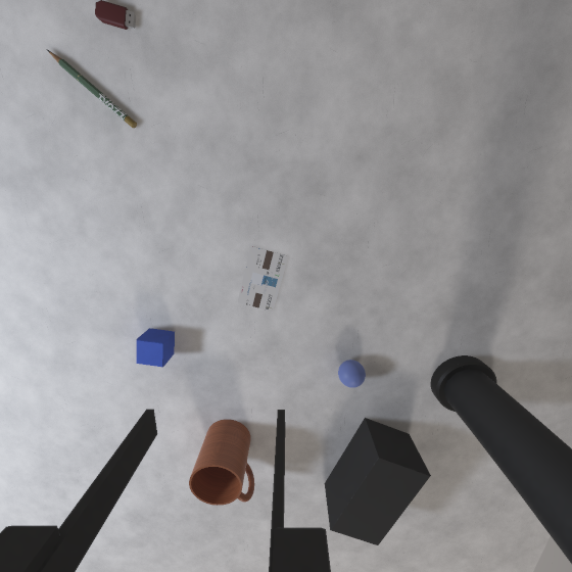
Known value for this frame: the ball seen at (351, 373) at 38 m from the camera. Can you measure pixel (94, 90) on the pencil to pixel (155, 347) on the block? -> 32.5 cm
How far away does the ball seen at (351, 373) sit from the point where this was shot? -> I think there's been a mix-up: it looks like 38.4 cm, not 38 m.
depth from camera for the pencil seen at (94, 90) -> 31.7 cm
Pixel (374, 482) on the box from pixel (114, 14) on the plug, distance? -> 66.9 cm
